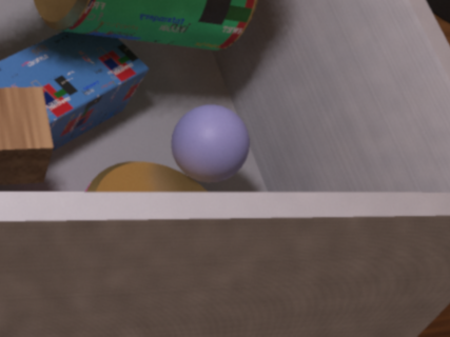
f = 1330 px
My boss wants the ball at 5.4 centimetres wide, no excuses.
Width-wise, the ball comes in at 4.2 centimetres.
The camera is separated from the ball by 70.9 centimetres.
